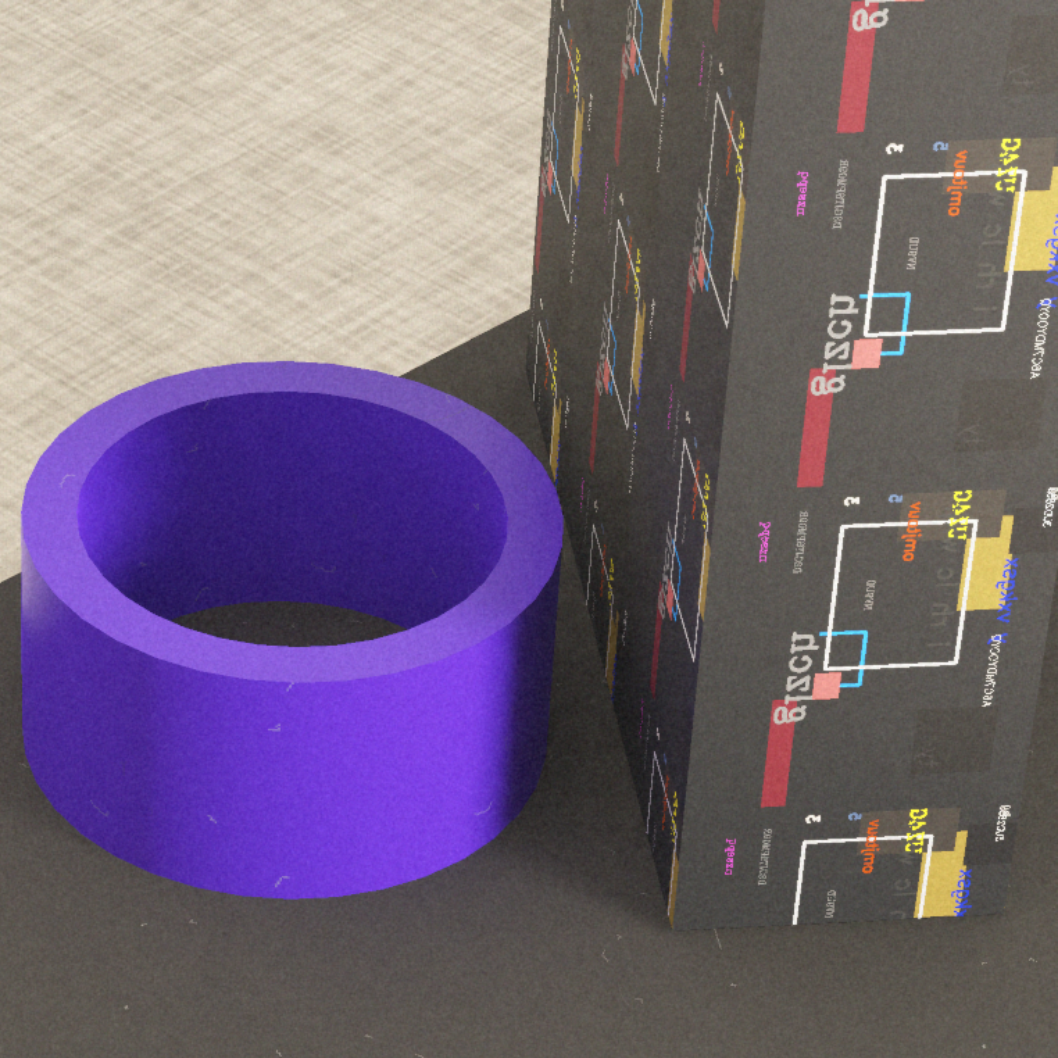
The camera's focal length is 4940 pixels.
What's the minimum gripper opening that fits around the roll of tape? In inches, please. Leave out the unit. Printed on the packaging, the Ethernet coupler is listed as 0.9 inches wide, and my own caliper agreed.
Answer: 3.7
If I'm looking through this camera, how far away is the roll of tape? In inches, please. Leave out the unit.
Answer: 33
